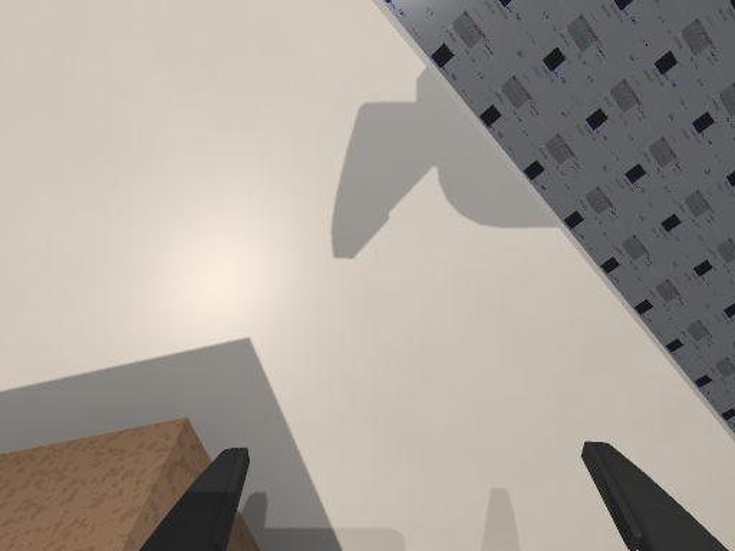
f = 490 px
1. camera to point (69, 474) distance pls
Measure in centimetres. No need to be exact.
18 centimeters.
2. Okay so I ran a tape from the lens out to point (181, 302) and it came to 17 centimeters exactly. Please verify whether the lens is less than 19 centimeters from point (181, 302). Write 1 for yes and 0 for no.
1
